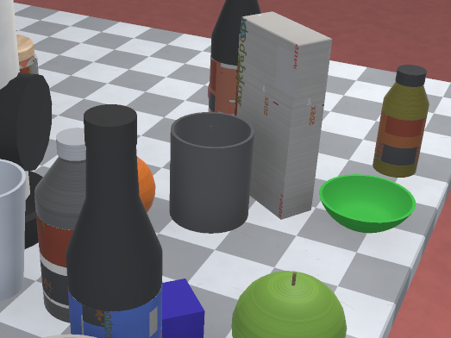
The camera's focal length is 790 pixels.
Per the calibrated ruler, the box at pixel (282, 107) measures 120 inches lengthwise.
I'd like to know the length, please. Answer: I think there's been a mix-up: it looks like 7.5 inches, not 120 inches.
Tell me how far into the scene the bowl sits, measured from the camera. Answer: 31.7 inches
